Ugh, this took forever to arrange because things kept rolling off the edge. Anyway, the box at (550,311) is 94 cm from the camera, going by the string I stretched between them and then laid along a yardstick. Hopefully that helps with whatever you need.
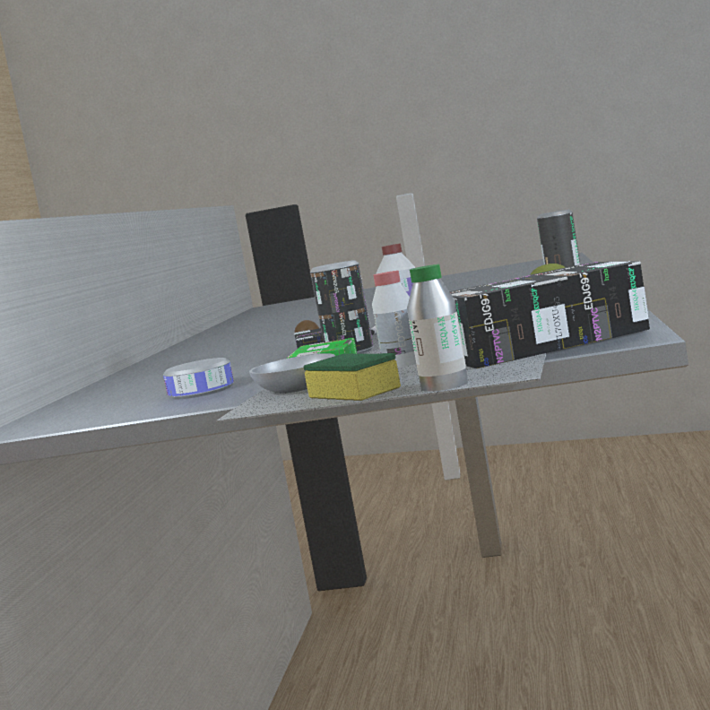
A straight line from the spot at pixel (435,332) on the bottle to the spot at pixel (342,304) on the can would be 31.7 cm long.
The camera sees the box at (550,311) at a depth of 94 cm.
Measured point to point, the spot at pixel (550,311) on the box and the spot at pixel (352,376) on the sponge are 20.9 cm apart.
